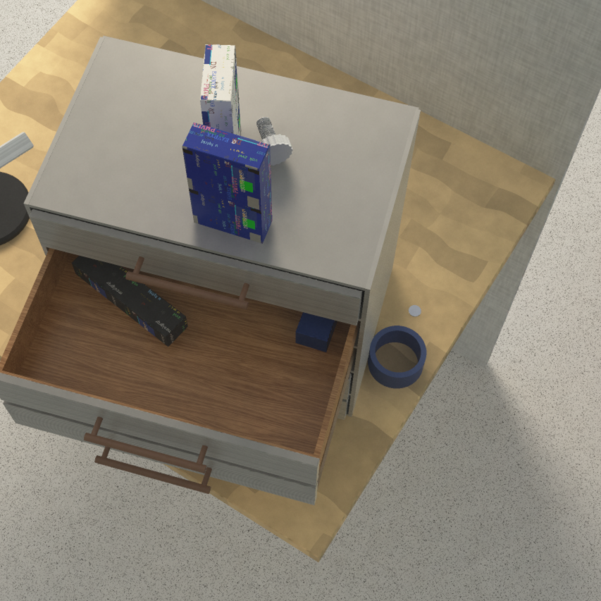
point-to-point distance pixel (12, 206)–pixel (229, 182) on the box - 0.78 m
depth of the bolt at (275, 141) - 1.42 m
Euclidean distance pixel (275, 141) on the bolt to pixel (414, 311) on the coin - 0.56 m
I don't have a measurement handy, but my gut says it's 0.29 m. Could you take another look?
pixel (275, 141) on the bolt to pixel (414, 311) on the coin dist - 0.56 m
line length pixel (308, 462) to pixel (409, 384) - 0.47 m
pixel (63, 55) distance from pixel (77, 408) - 0.94 m
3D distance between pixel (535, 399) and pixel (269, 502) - 1.22 m
